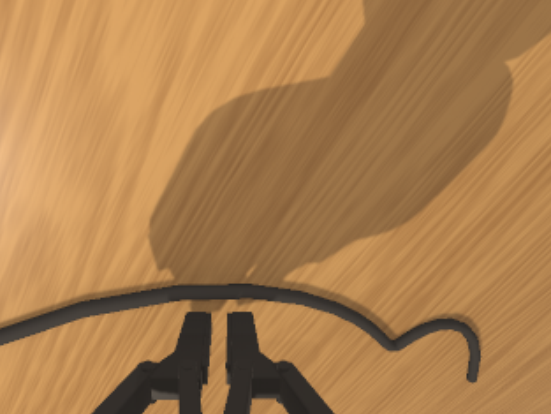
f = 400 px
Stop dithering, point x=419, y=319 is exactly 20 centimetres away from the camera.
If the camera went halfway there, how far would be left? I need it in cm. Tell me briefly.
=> Going by the figure you gave, it's 10 centimetres.
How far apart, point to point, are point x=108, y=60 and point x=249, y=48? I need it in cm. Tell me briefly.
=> I get 3.4 centimetres.
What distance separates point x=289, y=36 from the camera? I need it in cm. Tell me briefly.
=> That's 10.2 centimetres.
